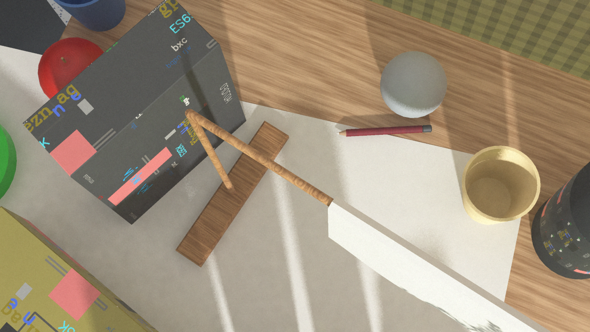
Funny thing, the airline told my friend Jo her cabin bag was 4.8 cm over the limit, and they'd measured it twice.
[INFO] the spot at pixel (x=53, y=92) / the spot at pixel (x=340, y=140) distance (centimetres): 29.3
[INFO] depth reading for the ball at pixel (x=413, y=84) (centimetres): 87
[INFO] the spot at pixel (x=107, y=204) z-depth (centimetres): 81.8
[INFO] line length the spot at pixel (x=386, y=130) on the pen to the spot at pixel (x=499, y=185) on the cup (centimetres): 12.6
